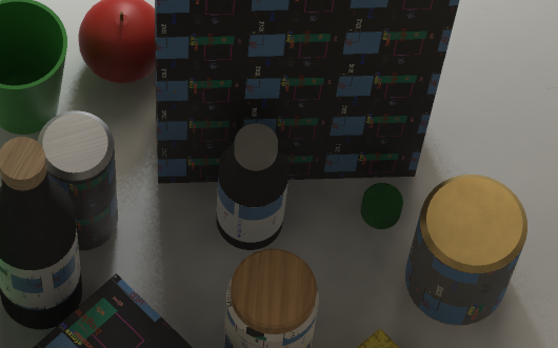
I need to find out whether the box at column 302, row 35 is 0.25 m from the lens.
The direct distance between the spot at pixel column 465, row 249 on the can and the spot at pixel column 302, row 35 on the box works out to 0.19 m.
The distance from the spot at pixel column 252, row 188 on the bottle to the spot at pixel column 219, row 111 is 0.06 m.
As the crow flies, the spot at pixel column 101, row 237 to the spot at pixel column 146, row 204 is 0.05 m.
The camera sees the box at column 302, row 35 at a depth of 1.39 m.
